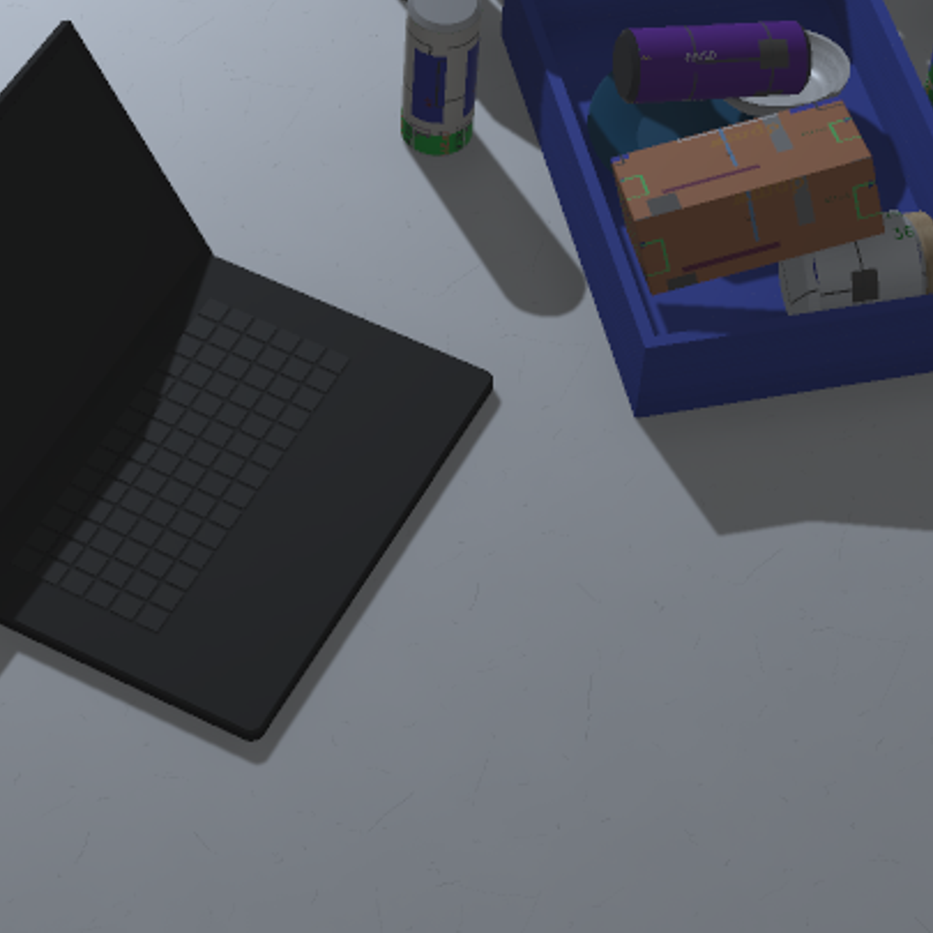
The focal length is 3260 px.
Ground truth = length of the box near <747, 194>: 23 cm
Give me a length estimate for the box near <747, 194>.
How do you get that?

Actual span: about 23.0 cm (given)
No estimate is needed, so the answer is 23.0 cm.
